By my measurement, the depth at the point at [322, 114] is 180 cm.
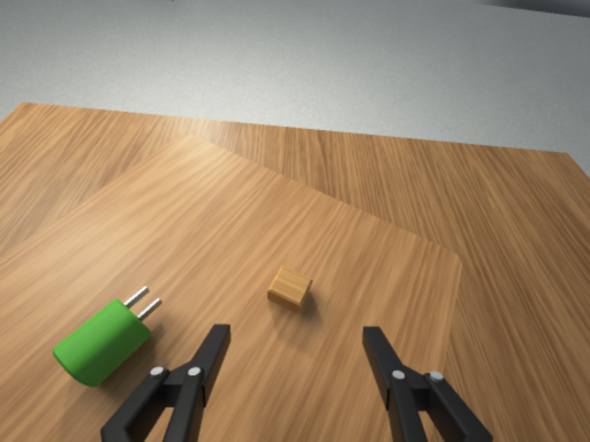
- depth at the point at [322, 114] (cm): 180
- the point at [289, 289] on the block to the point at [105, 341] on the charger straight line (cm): 11.2
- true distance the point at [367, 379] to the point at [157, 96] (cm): 199.5
